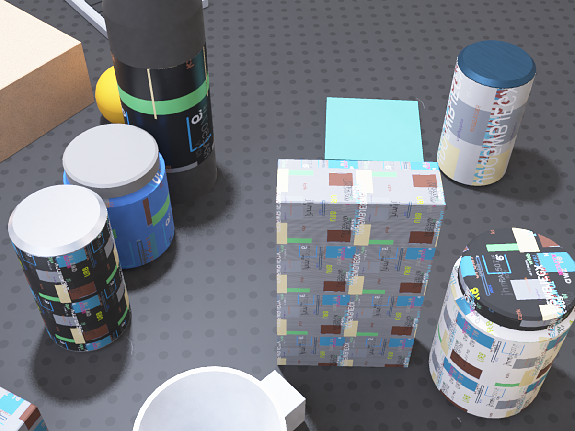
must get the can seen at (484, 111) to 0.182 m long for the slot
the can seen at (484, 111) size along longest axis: 0.132 m
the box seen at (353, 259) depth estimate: 0.476 m
